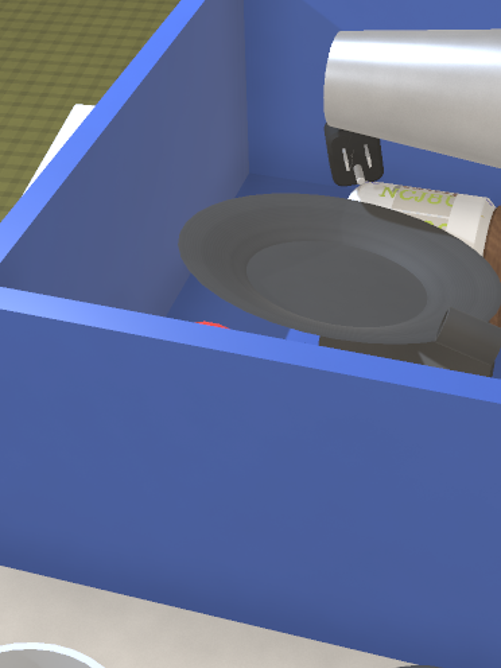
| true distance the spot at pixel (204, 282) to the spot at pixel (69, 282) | 75 mm |
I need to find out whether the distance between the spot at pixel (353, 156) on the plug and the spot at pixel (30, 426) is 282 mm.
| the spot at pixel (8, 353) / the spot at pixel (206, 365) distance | 92 mm |
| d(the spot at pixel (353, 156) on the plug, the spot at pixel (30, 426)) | 265 mm |
